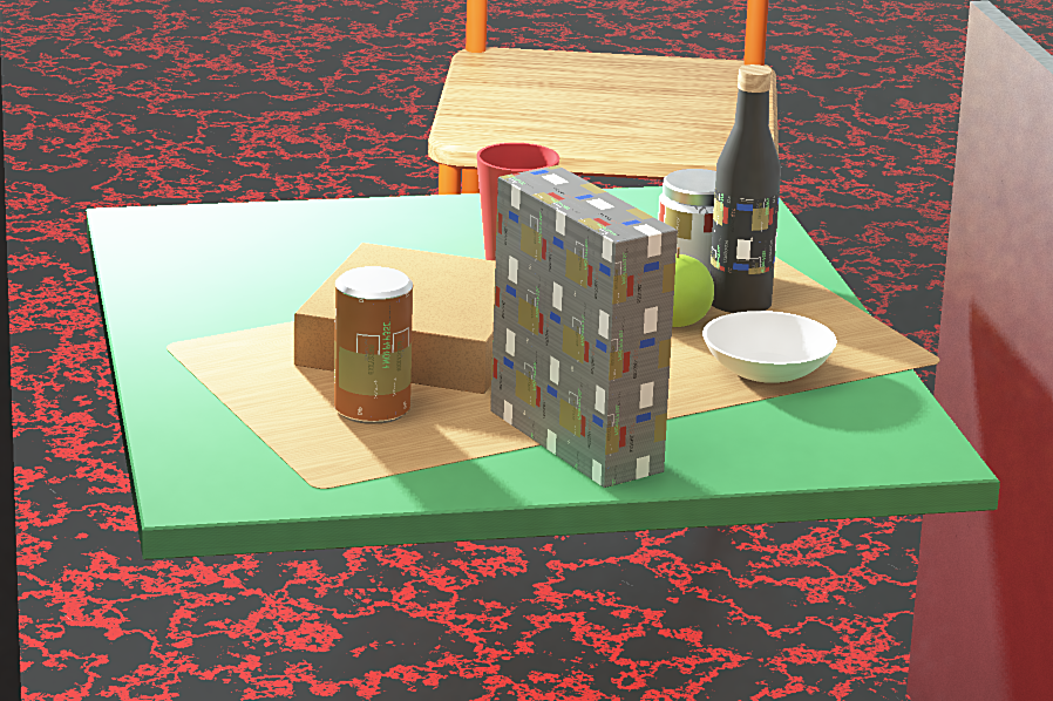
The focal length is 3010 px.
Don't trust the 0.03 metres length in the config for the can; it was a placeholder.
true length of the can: 0.13 metres
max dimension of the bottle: 0.23 metres
